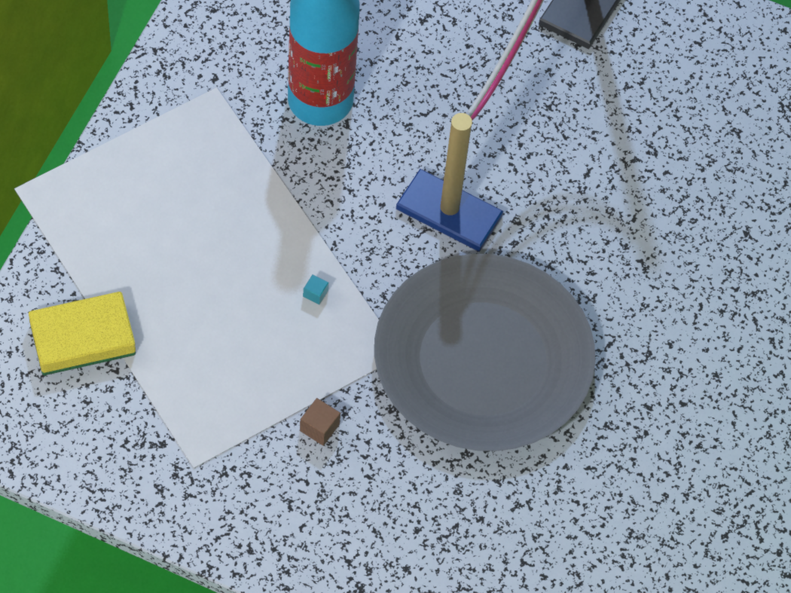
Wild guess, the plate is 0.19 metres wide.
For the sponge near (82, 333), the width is 0.07 metres.
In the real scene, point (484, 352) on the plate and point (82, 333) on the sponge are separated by 0.44 metres, point to point.
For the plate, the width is 0.24 metres.
